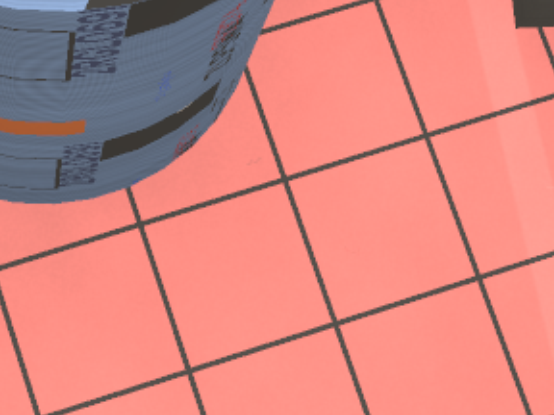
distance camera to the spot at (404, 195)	0.39 m.
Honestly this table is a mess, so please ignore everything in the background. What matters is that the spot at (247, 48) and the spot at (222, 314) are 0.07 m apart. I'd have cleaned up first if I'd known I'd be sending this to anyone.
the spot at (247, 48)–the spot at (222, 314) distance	0.07 m.
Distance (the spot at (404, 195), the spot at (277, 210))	0.03 m.
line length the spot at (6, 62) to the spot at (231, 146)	0.12 m.
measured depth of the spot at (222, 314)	0.4 m.
